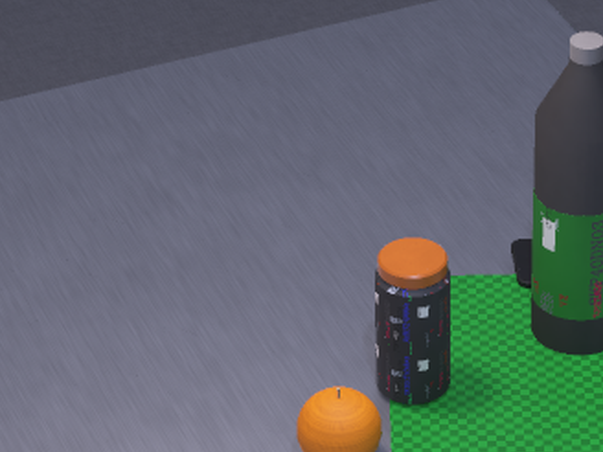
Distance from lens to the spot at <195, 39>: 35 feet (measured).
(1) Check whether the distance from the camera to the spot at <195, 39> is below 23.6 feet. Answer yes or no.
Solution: No
